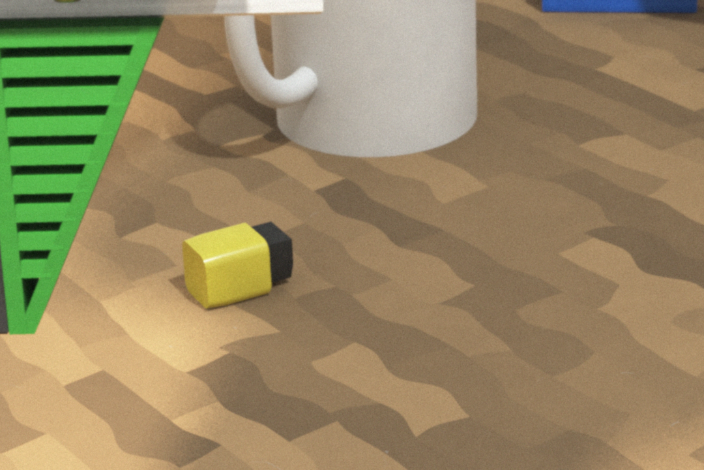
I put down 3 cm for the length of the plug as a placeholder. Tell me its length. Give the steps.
Depth ≈ 64.4 cm
Edge pixels: (184, 277), (292, 248)
Span in pixels = √((292 - 184)² + (277 - 248)²) = 112 px
Focal length ≈ 2060 px
Real span = depth × span in pixels / focal length = 64.4 × 112 / 2060 = 3.5 cm
